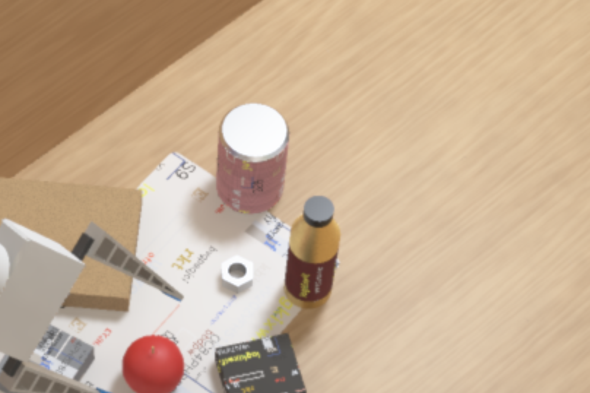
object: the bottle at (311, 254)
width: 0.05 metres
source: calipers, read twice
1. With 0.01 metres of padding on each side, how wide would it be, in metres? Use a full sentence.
That comes to 0.07 metres.
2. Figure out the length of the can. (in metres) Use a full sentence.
The longest visible dimension of the can is 0.12 metres.
